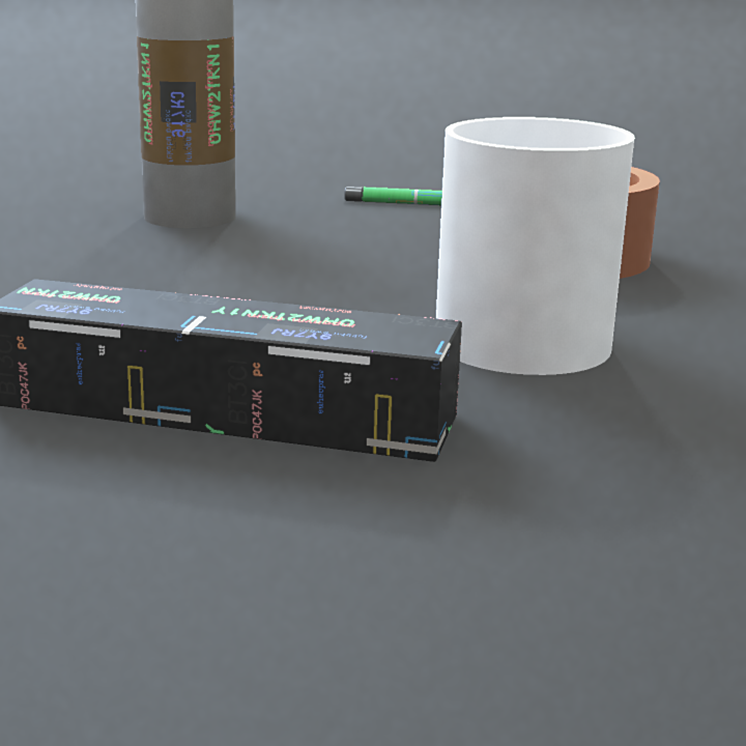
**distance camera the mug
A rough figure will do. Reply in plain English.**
The camera is separated from the mug by 20 inches.

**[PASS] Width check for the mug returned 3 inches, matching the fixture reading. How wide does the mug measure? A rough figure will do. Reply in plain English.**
The physical width of the mug comes out to 3 inches.

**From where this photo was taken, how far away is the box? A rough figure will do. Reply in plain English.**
The distance from the camera to the box is 17 inches.

